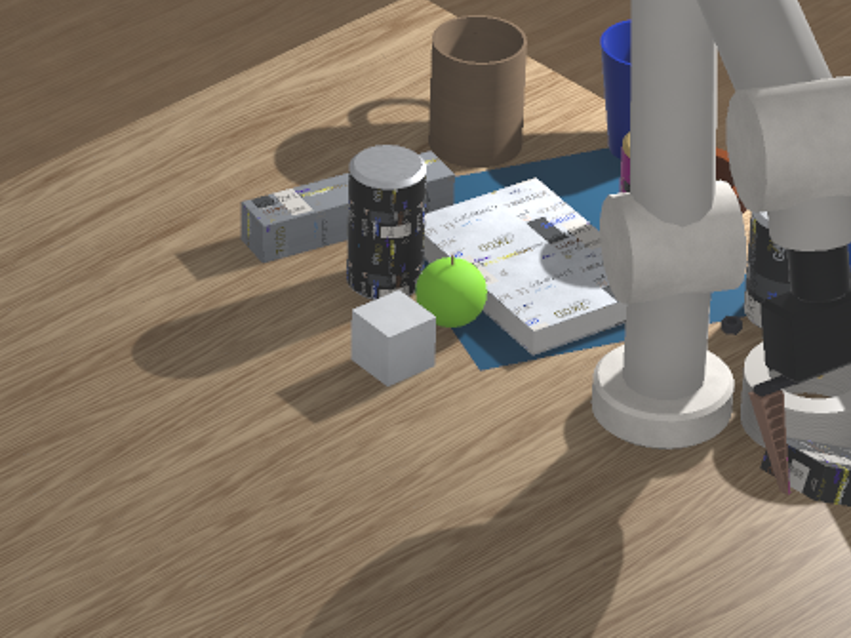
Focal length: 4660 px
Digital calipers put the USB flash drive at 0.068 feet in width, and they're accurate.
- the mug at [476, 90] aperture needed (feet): 0.3
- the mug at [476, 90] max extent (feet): 0.4
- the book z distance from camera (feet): 13.2
